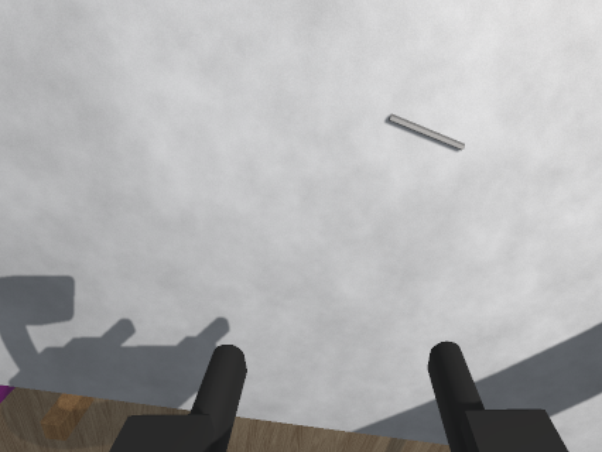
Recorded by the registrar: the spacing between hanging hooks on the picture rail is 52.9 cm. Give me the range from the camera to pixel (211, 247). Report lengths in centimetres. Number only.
30.5
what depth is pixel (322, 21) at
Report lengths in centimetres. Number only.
22.6
